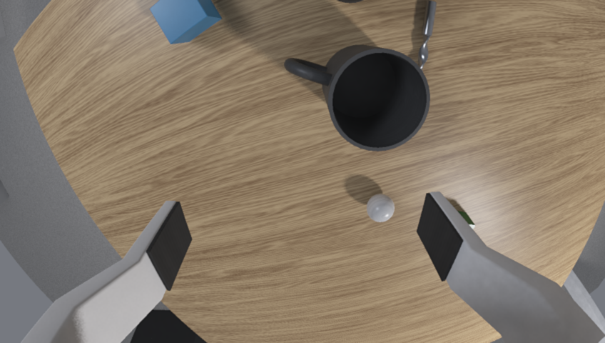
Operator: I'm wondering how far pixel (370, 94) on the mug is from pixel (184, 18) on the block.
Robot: 18.9 centimeters
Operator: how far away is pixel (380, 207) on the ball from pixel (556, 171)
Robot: 33.7 centimeters
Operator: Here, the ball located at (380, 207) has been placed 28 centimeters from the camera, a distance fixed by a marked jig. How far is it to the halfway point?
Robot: 14 centimeters
